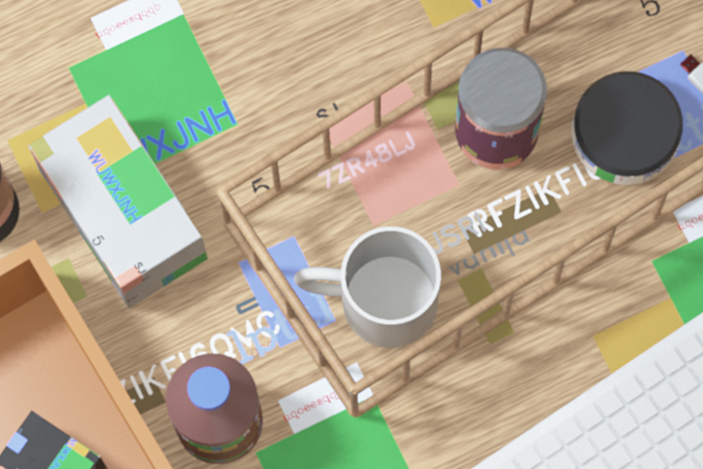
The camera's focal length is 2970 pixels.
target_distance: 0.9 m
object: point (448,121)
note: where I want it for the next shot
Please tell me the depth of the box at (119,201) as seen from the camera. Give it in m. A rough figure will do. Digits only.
2.2
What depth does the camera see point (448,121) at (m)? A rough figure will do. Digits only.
2.3
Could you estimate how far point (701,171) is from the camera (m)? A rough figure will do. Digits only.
2.3
